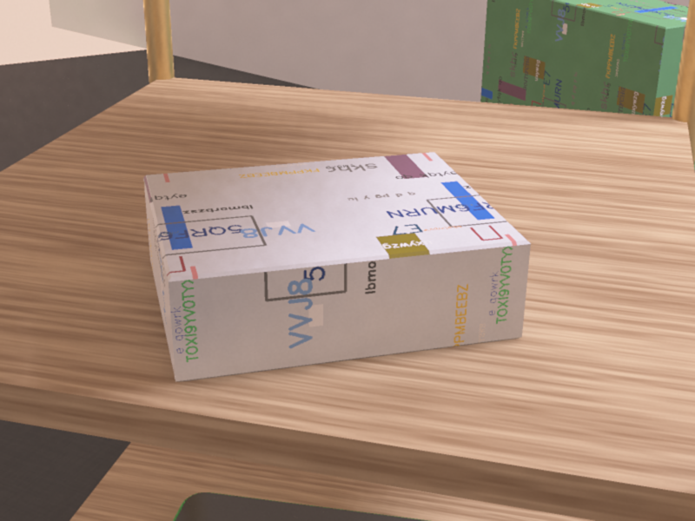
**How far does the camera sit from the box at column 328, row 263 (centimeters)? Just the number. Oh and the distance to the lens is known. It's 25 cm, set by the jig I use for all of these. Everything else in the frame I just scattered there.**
25

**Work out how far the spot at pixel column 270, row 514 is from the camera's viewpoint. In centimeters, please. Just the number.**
47.5

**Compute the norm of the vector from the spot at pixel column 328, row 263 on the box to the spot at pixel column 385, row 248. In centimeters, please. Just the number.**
1.6

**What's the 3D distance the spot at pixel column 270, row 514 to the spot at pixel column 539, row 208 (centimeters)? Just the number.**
20.8

